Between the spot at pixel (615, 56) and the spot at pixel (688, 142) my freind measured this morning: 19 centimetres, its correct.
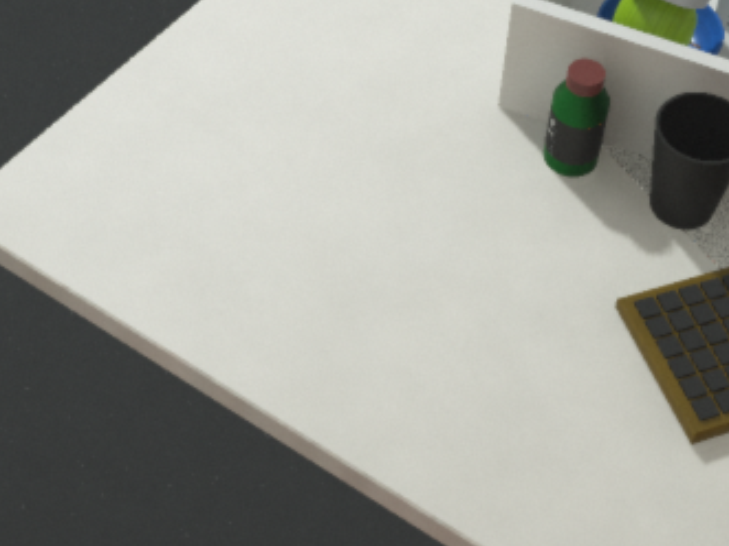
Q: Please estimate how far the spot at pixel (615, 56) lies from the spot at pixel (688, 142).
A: 19 centimetres.
